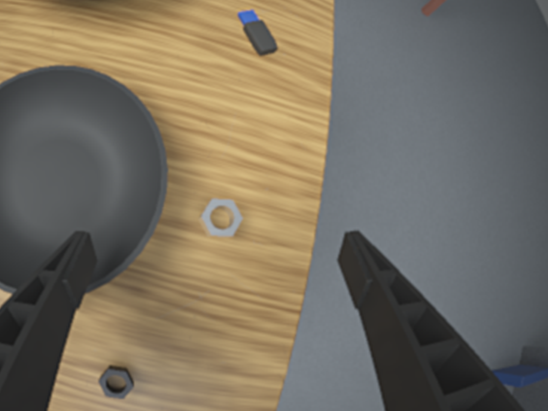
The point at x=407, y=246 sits 1337 mm from the camera.
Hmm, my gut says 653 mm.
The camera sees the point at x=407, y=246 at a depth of 1337 mm.
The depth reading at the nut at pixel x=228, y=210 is 179 mm.
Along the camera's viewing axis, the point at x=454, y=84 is 1718 mm out.
